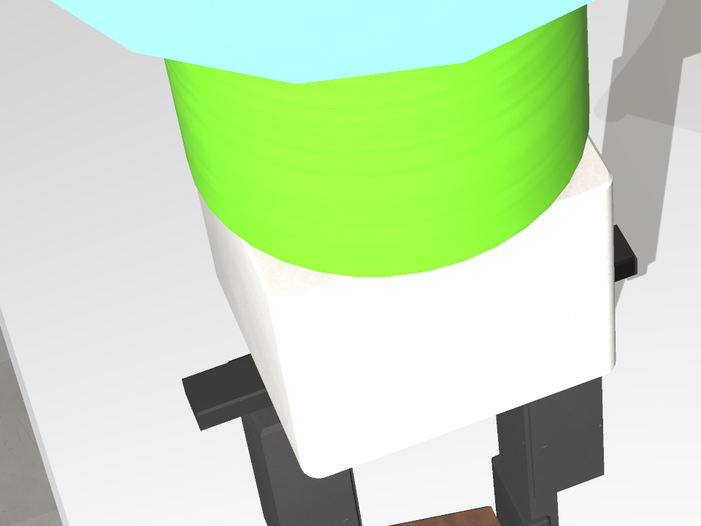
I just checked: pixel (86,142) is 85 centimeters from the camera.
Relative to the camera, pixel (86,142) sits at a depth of 85 centimeters.
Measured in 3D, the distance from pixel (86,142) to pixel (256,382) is 39.3 centimeters.
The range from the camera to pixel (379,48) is 33.3 centimeters.
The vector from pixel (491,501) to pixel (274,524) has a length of 23.6 centimeters.
